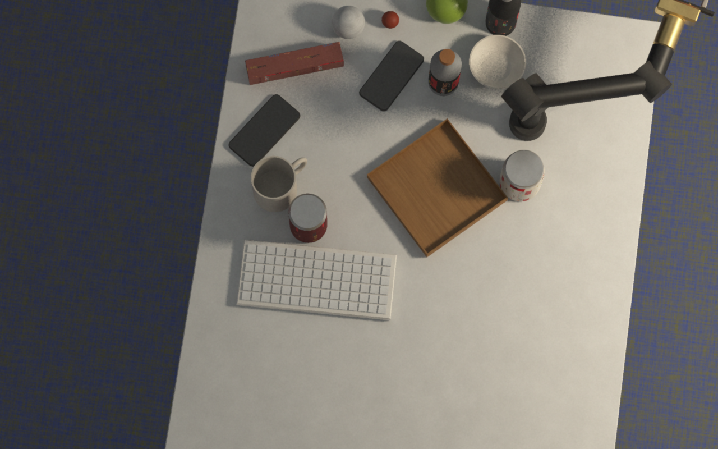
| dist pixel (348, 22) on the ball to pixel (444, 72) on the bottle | 0.8 ft |
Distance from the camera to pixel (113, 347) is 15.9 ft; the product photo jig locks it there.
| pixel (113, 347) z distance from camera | 15.9 ft |
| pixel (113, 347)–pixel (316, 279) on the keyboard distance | 2.7 ft |
